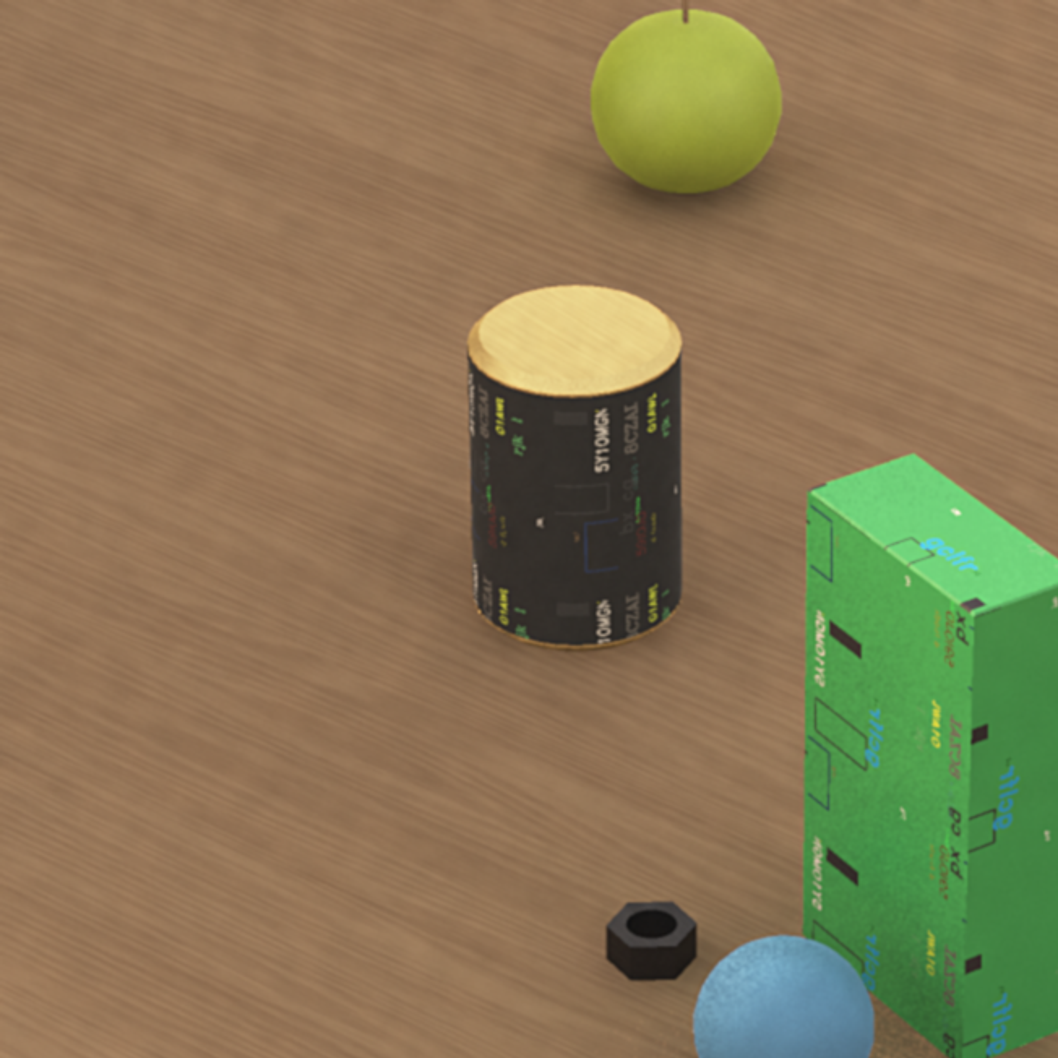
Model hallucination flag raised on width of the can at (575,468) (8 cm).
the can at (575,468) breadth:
7 cm
